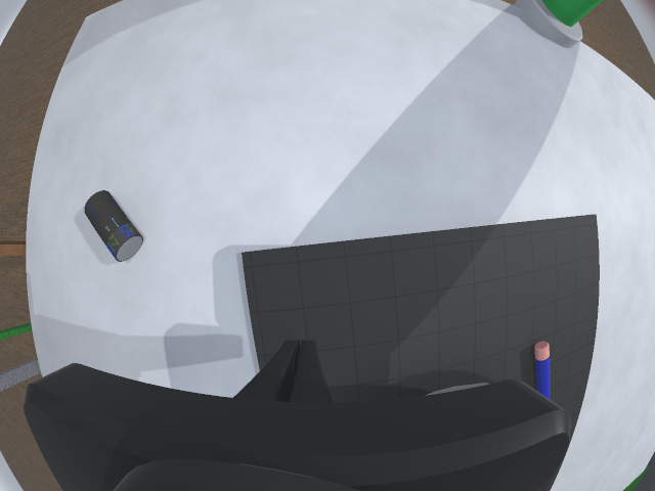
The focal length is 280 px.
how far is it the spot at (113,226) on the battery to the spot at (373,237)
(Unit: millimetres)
175
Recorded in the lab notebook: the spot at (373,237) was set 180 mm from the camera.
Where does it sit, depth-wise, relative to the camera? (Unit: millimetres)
180
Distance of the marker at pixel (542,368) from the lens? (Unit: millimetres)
172
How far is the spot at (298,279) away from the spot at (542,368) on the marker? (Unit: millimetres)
219
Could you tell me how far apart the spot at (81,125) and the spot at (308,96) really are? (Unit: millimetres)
224
